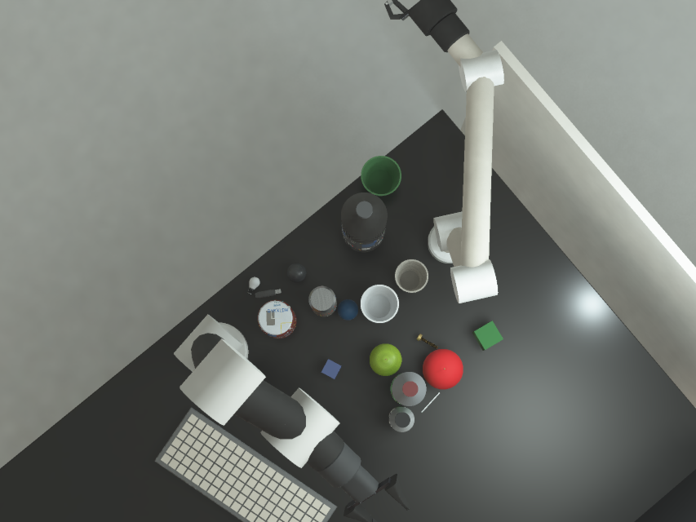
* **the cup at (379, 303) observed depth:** 8.2 ft
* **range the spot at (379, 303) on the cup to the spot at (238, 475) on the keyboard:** 1.5 ft
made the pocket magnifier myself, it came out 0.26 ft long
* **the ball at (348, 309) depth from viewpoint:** 8.1 ft
